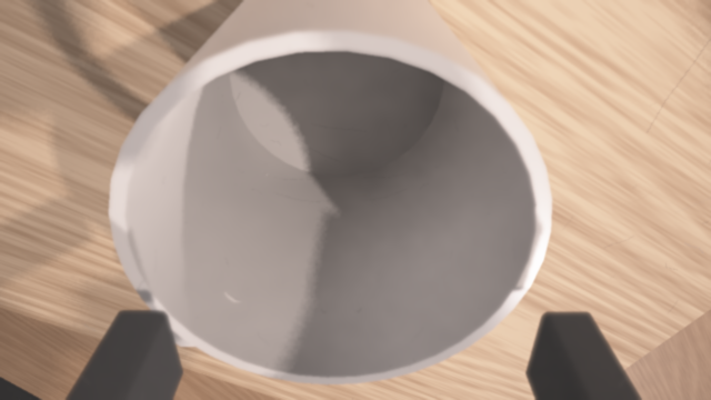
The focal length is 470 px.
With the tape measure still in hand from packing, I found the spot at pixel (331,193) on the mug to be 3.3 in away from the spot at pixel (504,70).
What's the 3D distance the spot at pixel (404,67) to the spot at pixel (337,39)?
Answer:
about 4.3 in
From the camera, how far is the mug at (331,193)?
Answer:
about 7.5 in
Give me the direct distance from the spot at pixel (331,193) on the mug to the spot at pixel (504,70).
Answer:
3.3 in
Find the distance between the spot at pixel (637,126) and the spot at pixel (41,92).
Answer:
about 9.6 in
